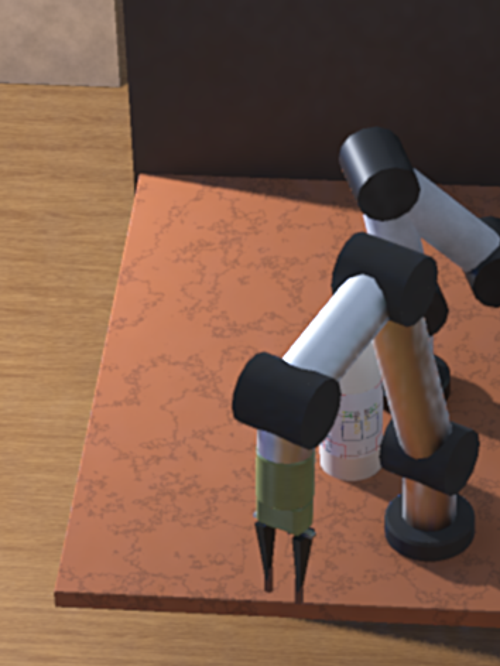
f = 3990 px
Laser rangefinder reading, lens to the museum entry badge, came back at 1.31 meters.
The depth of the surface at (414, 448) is 5.29 meters.
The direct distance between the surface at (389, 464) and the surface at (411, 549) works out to 0.13 meters.
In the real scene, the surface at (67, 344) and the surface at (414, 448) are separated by 1.97 meters, point to point.
